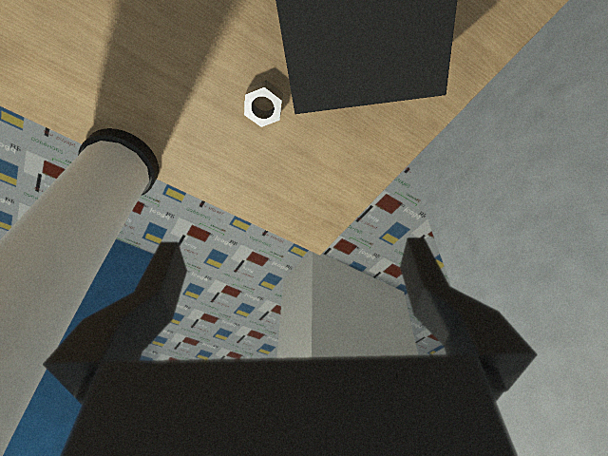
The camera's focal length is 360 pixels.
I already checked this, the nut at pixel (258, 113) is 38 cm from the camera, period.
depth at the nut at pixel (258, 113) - 38 cm.
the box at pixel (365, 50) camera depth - 28 cm.
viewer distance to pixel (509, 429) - 52 cm.
